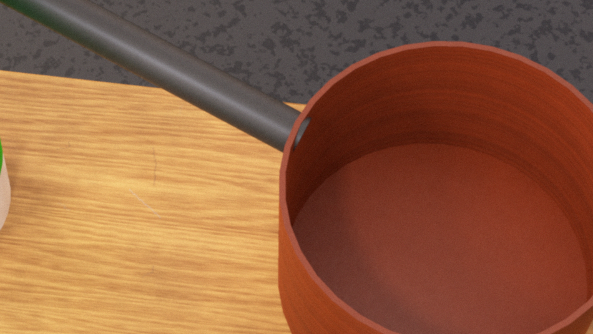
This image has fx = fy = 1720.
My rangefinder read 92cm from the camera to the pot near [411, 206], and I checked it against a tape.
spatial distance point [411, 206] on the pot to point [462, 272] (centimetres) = 5
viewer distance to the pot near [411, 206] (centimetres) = 92
